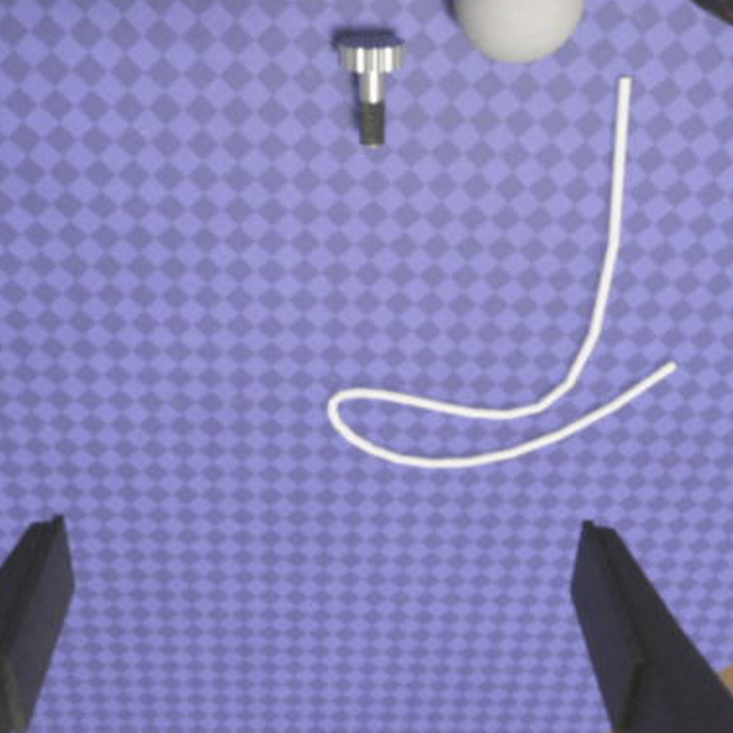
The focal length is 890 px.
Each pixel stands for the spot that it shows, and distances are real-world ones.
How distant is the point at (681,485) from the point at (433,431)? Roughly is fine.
13 centimetres
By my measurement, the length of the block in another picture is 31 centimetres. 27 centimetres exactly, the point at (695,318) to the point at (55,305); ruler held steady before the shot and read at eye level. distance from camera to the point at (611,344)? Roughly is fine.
39 centimetres
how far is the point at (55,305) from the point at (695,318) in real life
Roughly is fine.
27 centimetres
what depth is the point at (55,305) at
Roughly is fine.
37 centimetres
